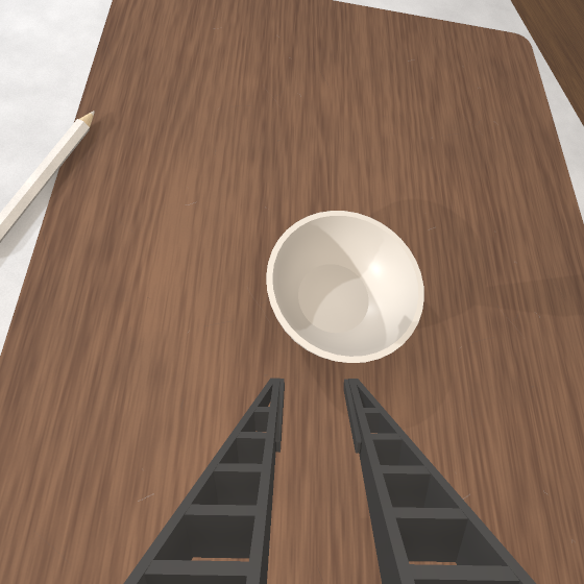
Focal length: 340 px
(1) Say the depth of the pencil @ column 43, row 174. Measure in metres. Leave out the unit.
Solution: 0.188
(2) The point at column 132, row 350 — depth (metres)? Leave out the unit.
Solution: 0.171
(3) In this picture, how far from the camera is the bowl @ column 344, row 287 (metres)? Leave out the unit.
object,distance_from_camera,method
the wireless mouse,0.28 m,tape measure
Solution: 0.194
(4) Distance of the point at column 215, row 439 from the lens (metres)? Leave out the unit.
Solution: 0.163
